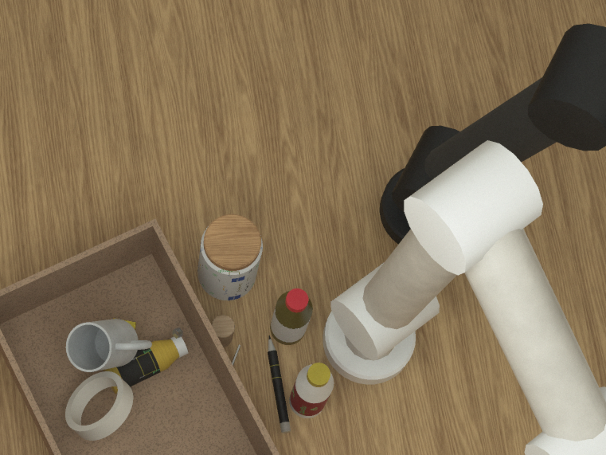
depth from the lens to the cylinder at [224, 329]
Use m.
About 2.15 meters.
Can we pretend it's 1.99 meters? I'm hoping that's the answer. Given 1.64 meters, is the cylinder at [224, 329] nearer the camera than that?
No.
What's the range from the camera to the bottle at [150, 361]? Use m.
About 2.13 meters.
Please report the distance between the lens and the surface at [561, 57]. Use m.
About 1.76 meters.
